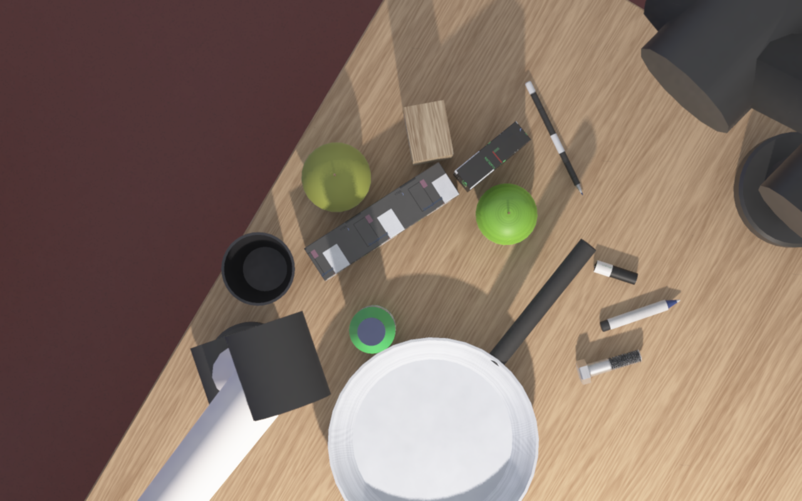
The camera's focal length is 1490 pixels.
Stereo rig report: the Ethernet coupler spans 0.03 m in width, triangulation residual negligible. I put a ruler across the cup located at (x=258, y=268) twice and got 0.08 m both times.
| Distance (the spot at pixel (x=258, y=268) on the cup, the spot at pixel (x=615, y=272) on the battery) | 0.39 m |
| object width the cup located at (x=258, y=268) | 0.08 m |
